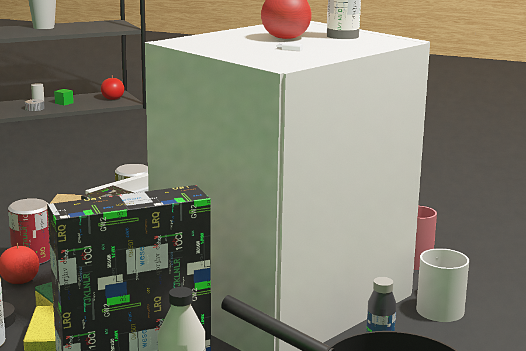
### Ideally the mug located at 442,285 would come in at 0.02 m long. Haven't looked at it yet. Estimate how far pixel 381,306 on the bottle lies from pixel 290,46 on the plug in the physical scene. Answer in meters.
0.42 m

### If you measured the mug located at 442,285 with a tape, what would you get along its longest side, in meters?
0.13 m

